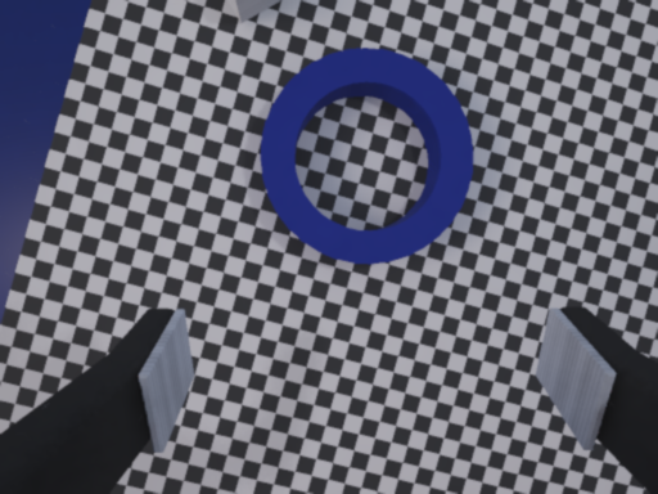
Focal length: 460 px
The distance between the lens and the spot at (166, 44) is 0.251 m.
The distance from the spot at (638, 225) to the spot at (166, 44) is 0.29 m.
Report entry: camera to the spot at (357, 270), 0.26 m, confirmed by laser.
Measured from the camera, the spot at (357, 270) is 0.26 m away.
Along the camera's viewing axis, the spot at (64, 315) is 0.249 m out.
